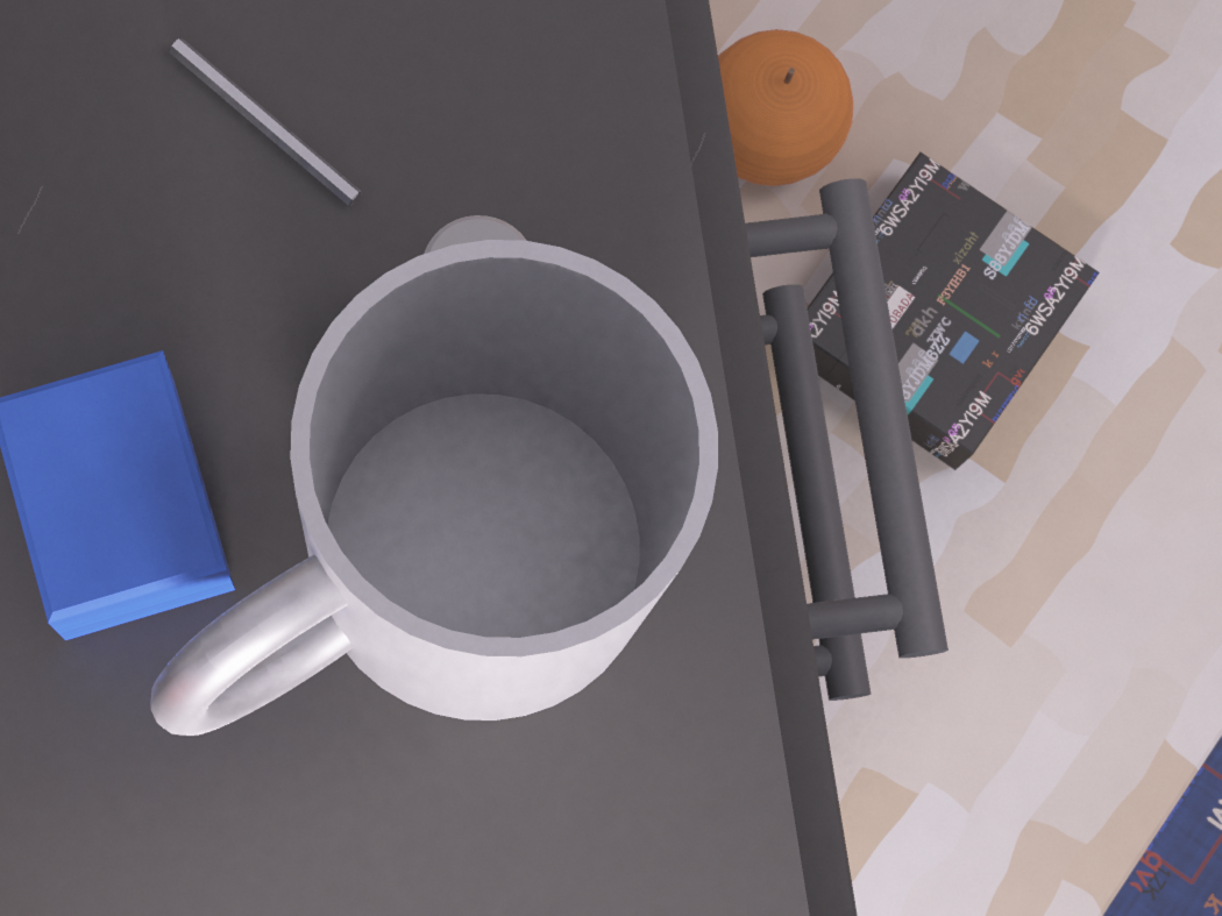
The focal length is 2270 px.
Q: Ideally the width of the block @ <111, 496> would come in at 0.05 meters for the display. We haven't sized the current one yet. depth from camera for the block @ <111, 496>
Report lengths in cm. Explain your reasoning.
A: Physical size: about 3.5 cm
Edge pixels: (21, 522), (199, 470)
Apparent size = sqrt((199 - 21)^2 + (522 - 470)^2) = 185 px
Distance from the camera = focal length * physical size / apparent size = 2270 * 3.5 / 185 = 42.9 cm
